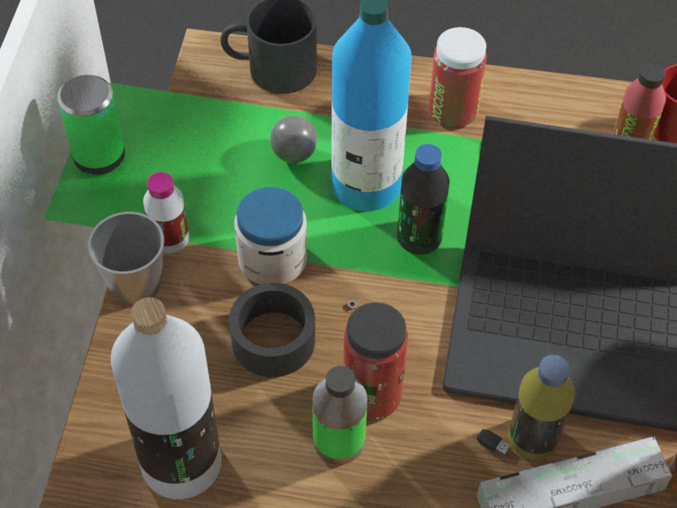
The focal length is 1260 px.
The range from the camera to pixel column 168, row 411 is 118.3 cm.
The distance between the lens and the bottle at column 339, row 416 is 128.9 cm.
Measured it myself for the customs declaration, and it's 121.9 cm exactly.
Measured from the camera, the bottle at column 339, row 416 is 121.9 cm away.
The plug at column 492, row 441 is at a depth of 130.7 cm.
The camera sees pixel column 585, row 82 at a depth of 160.1 cm.
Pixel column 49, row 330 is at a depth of 165 cm.
